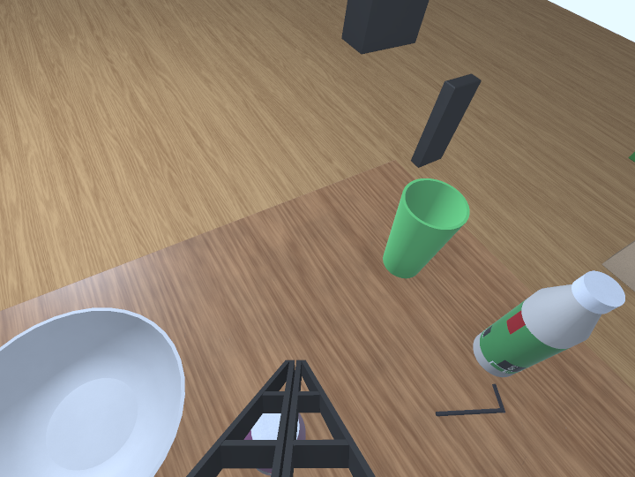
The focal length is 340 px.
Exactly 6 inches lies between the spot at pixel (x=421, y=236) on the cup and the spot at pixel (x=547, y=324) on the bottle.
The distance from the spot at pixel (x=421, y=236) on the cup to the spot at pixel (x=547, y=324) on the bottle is 6 inches.
